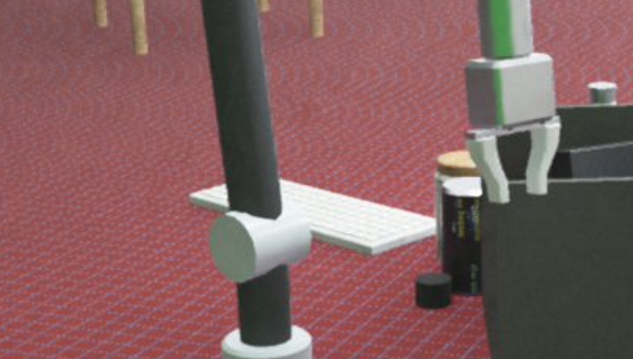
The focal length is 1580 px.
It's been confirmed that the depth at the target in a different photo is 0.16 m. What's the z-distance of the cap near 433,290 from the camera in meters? 1.71
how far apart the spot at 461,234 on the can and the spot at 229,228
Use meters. 0.33
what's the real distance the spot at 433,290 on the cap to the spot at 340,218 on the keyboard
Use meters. 0.32
